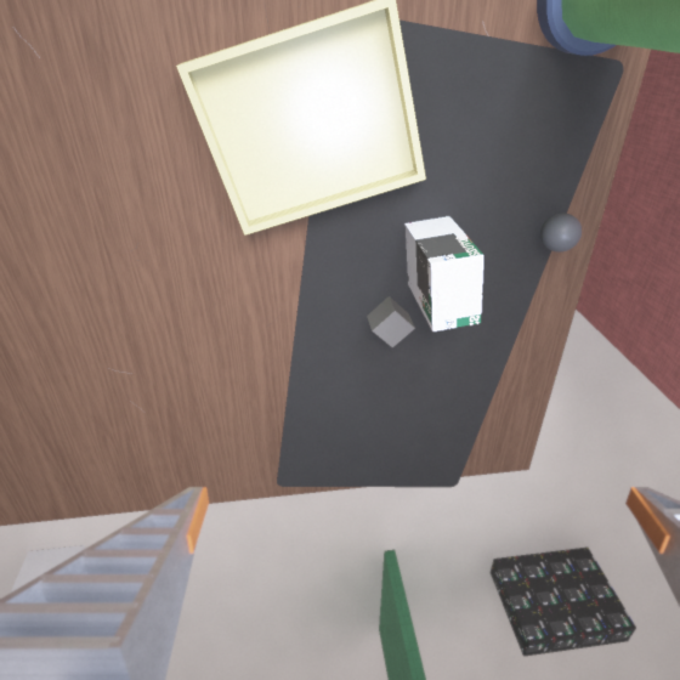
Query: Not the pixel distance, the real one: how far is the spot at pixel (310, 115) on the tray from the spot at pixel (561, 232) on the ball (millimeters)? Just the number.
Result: 265
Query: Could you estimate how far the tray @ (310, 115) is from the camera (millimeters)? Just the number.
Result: 435
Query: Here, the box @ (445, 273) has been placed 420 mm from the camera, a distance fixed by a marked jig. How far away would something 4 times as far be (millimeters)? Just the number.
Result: 1680
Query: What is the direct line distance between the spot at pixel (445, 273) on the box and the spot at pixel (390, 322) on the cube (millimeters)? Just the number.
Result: 108
